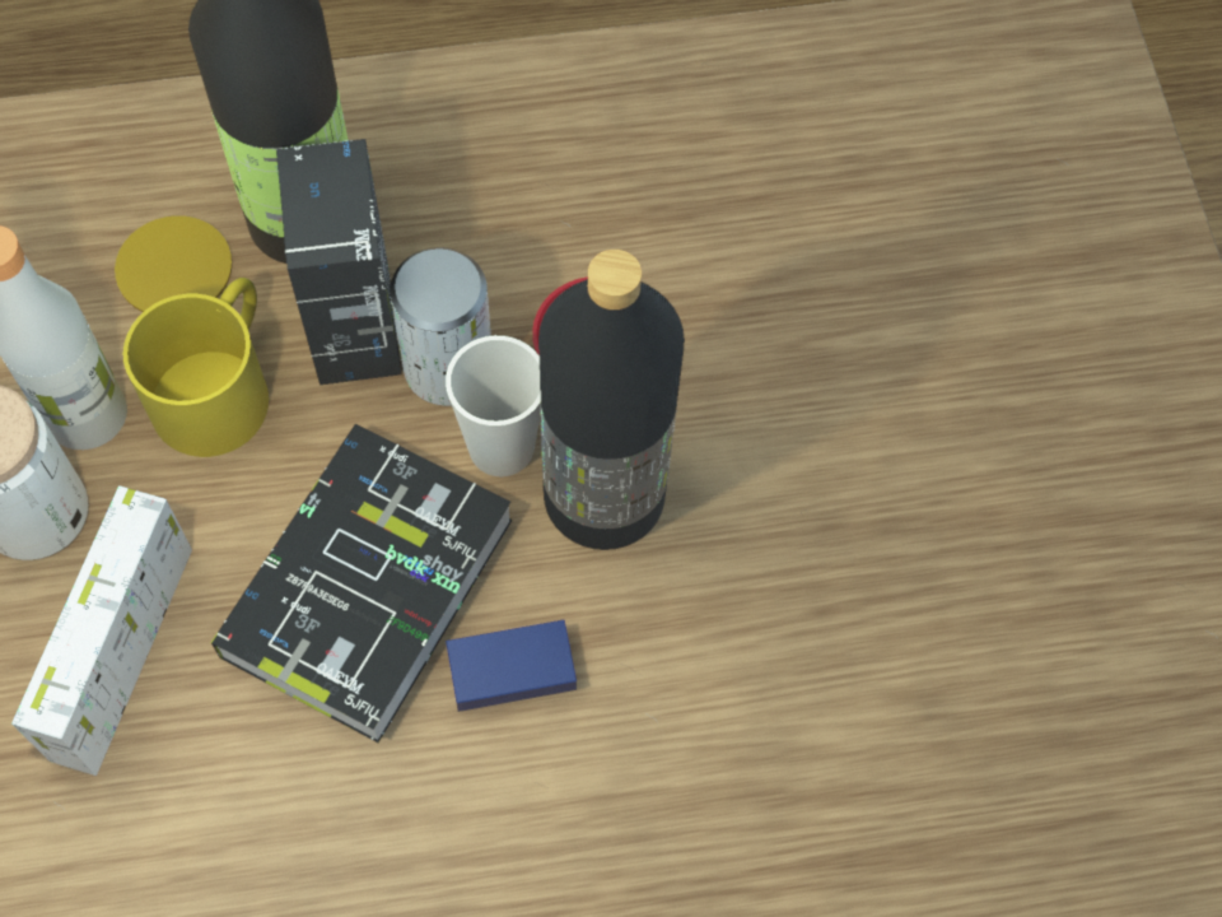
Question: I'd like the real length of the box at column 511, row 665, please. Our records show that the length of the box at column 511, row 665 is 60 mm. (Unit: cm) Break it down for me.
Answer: Real size ≈ 6.0 cm (given)
So the length is 6.0 cm.
